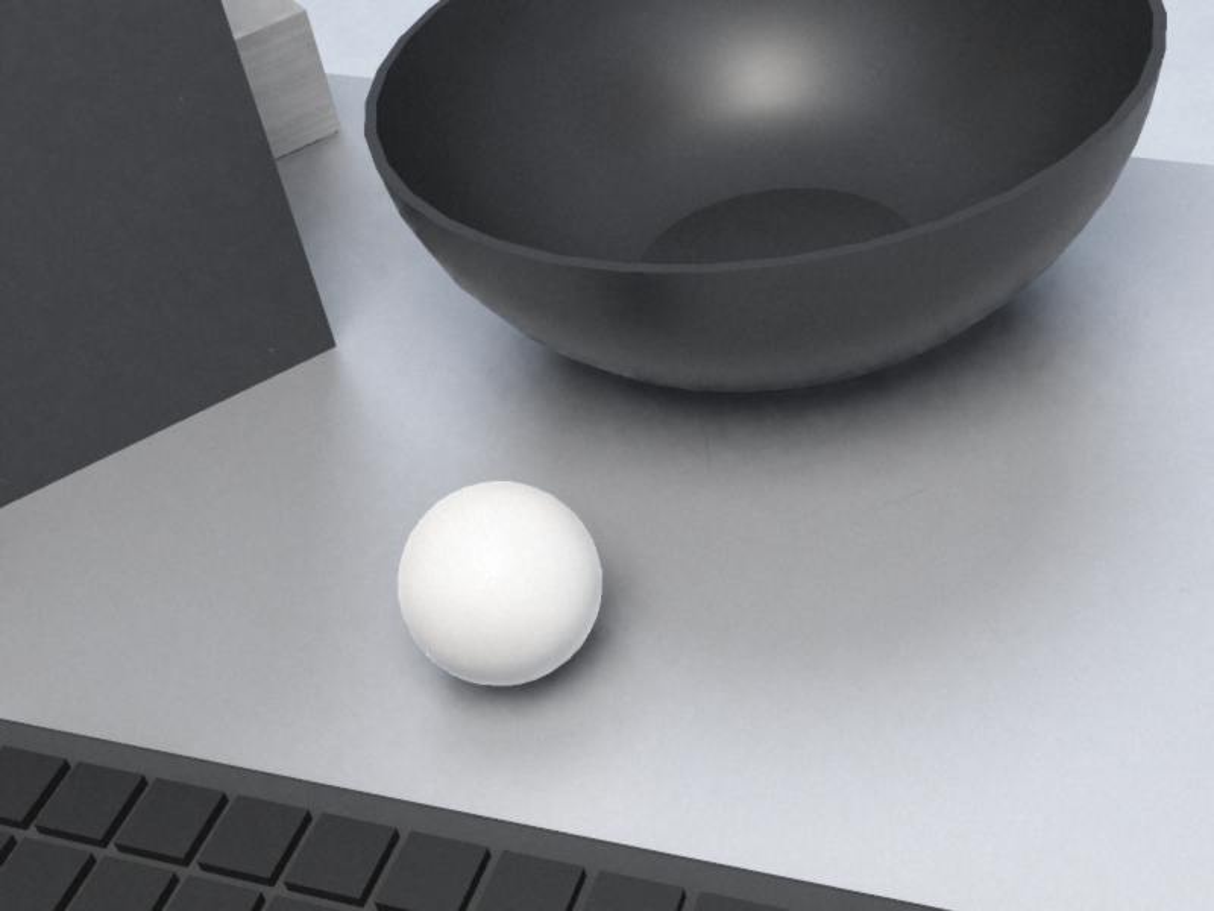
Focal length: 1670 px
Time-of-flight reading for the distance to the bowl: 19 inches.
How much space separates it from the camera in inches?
According to the information above, 19 inches.

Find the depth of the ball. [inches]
13 inches.

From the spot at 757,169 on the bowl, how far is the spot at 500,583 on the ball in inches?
Straight line: 8 inches.

